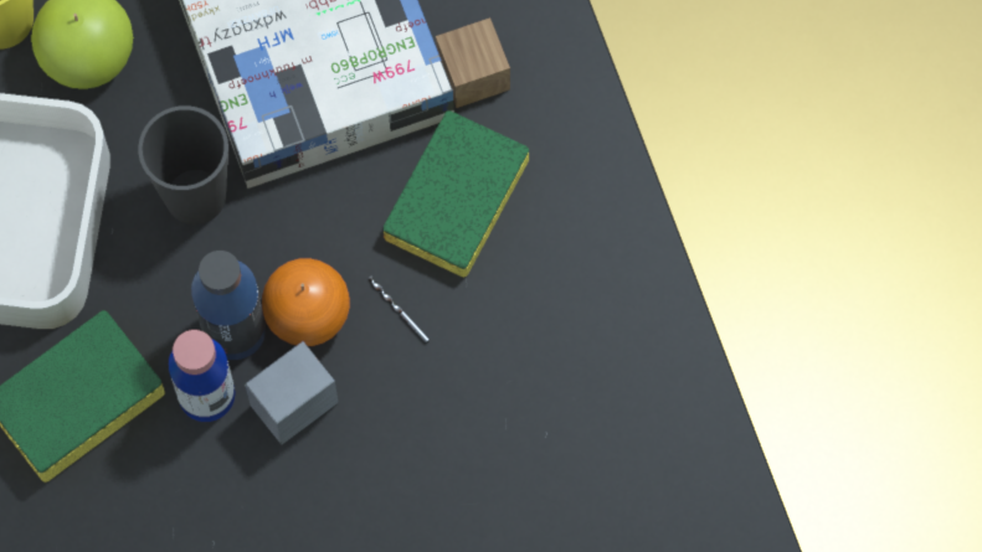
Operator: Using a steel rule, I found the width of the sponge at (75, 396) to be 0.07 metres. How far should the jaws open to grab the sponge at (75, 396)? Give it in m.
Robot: 0.07 metres wide.
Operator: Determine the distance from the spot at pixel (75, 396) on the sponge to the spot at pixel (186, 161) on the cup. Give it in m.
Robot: Straight line: 0.18 metres.
